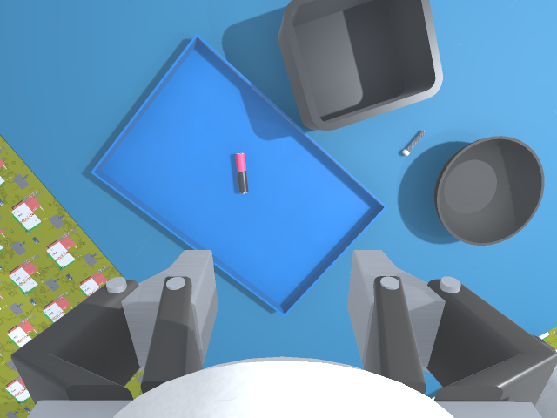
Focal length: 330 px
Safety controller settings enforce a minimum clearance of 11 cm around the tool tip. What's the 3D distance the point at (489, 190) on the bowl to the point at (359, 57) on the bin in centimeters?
About 22.4 cm.

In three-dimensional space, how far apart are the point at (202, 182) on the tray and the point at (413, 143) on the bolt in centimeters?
About 24.6 cm.

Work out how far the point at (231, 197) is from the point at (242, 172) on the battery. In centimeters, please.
About 3.4 cm.

